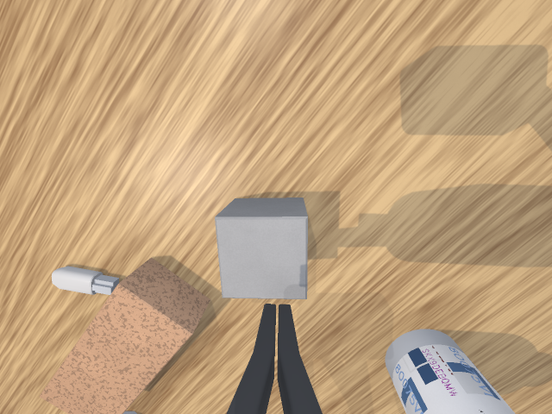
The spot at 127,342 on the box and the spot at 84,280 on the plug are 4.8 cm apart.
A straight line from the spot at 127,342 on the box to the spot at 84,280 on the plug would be 4.8 cm long.
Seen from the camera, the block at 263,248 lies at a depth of 9.7 cm.
